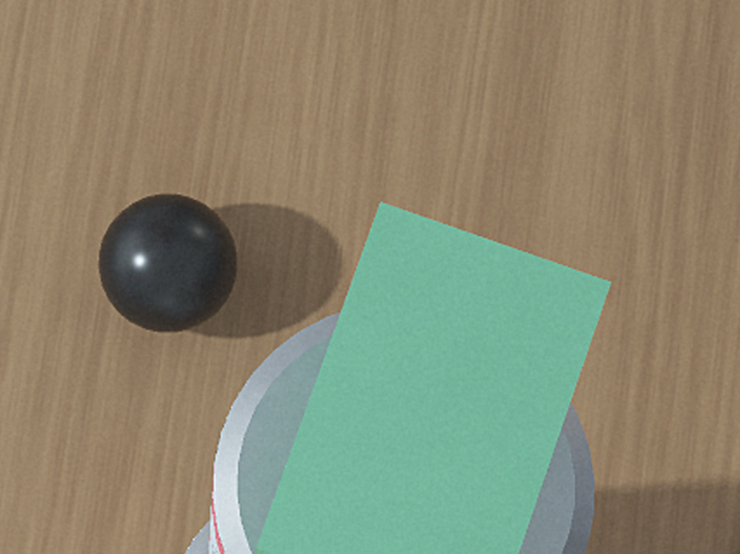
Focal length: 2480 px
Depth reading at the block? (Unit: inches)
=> 14.6
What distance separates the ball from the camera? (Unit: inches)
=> 26.7
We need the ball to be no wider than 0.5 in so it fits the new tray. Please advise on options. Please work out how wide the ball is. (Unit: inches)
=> 1.5
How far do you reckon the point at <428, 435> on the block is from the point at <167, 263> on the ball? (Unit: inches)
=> 12.3
